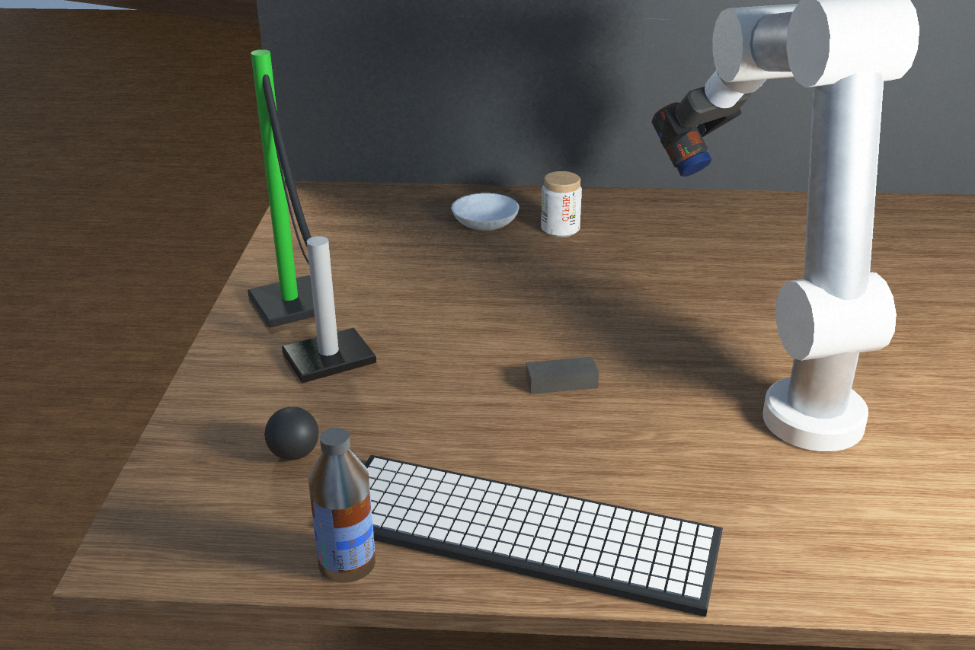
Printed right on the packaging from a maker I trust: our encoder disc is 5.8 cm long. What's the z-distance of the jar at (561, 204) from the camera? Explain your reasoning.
Real size ≈ 11.3 cm
Opposite edges: (560, 237), (562, 171)
Apparent size = √((562 - 560)² + (237 - 171)²) = 66 px
Focal length ≈ 1040 px
Depth = focal length × real size / apparent size = 1040 × 11.3 / 66 = 178.1 cm
